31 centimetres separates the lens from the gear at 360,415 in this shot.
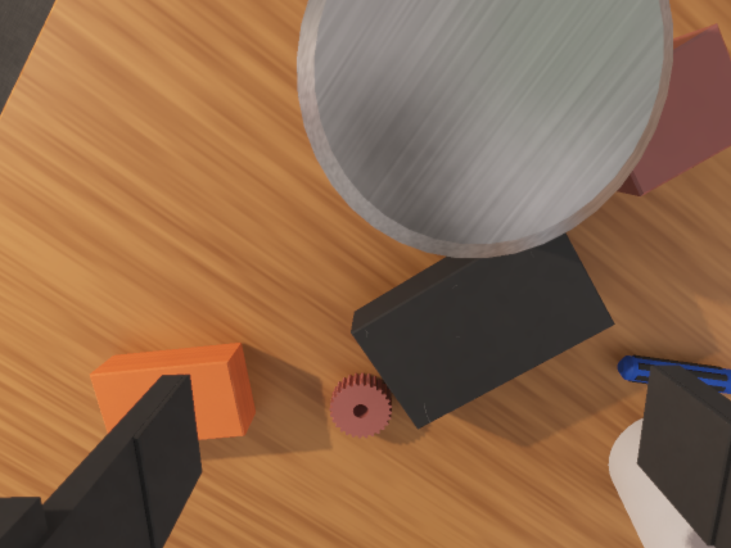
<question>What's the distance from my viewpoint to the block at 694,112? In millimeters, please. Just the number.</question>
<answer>213</answer>
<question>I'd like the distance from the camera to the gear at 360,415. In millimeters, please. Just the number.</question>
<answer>310</answer>
